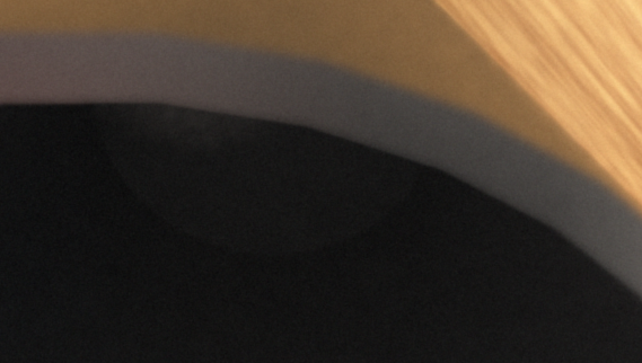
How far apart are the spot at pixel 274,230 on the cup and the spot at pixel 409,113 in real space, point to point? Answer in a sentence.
A string stretched from the spot at pixel 274,230 on the cup to the spot at pixel 409,113 would measure 3.6 inches.
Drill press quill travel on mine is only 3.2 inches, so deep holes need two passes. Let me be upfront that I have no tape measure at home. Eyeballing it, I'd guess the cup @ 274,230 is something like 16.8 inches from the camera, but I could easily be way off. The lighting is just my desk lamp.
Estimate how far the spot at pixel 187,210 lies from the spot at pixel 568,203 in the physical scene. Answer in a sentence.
The Euclidean distance from the spot at pixel 568,203 to the spot at pixel 187,210 measures 3.6 inches.
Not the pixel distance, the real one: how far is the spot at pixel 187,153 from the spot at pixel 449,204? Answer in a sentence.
The direct distance between the spot at pixel 187,153 and the spot at pixel 449,204 works out to 1.5 inches.
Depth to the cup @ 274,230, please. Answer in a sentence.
Seen from the camera, the cup @ 274,230 lies at a depth of 4.9 inches.
